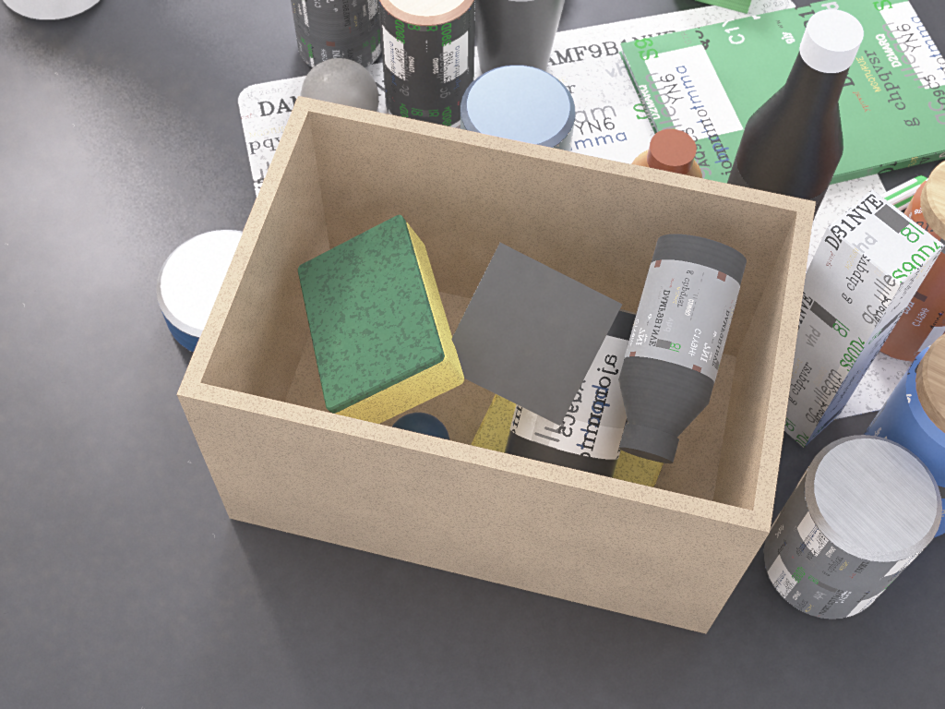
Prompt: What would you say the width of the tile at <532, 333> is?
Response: around 3 inches

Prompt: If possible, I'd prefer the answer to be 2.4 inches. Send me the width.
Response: around 3 inches

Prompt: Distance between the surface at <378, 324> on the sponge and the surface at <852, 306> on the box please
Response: around 10.1 inches

